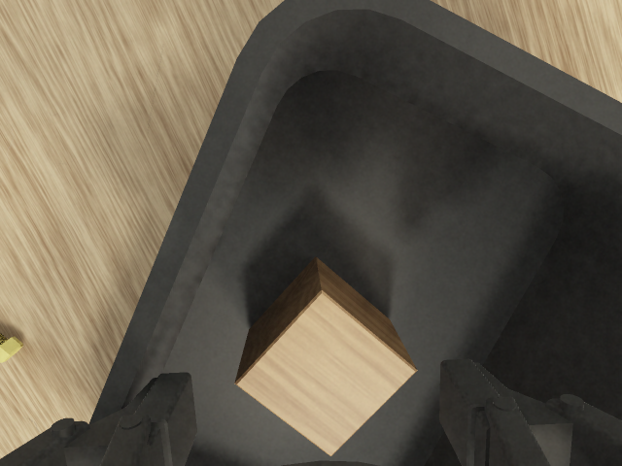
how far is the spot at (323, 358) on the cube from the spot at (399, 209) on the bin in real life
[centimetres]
7 centimeters

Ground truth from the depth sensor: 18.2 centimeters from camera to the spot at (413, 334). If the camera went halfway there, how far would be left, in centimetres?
9.1 centimeters

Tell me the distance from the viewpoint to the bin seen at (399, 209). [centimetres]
17.1 centimeters

